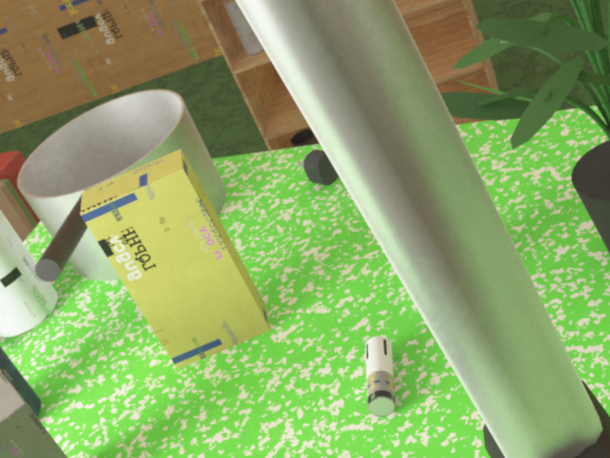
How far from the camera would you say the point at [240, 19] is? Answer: 2217 millimeters
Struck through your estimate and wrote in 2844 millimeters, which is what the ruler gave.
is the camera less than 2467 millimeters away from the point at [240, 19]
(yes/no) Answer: No
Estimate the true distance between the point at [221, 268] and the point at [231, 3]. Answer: 1831 millimeters
